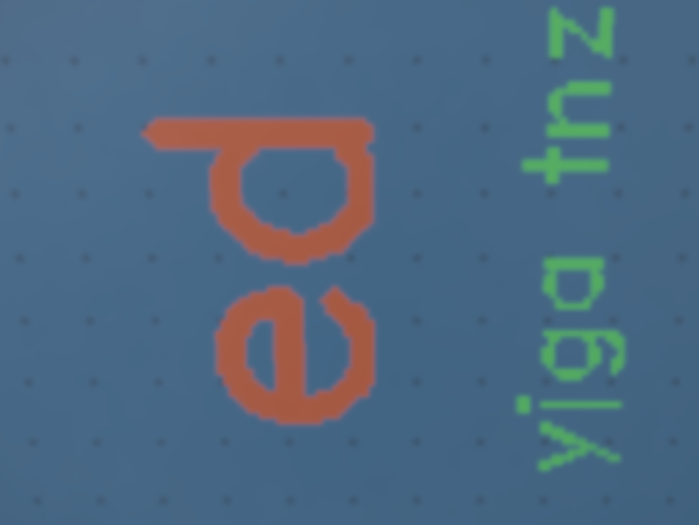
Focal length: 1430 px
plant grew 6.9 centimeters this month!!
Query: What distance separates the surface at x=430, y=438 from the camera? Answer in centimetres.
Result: About 18 centimeters
